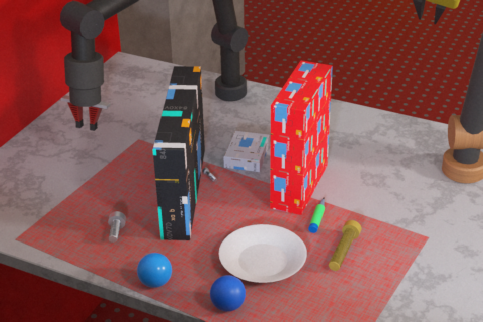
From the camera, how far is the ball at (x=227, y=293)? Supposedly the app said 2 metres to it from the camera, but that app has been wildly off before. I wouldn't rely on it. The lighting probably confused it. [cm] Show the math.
Real size ≈ 5.5 cm
Opposite edges: (210, 293), (245, 293)
Size in the image = 245 − 210 = 35 px
Focal length ≈ 860 px
Distance from the camera = focal length × real size ÷ size in the image = 860 × 5.5 ÷ 35 = 135.1 cm
